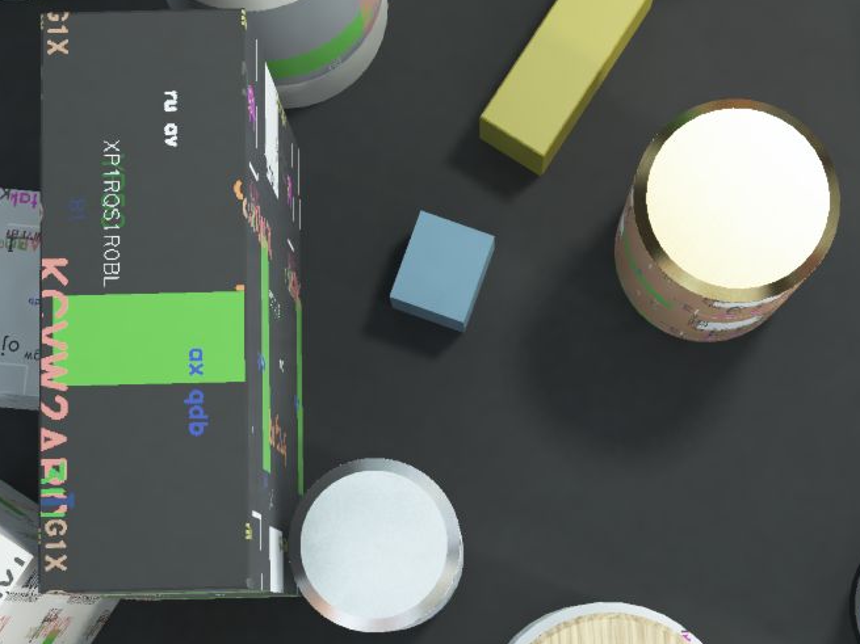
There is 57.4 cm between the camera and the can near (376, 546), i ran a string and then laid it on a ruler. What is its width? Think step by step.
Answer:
Distance ≈ 57.4 cm (from the question)
Edge pixels: (289, 544), (462, 544)
Span in pixels = 462 − 289 = 173 px
Focal length ≈ 2510 px
Physical span = distance × span in pixels / focal length = 57.4 × 173 / 2510 = 4.0 cm
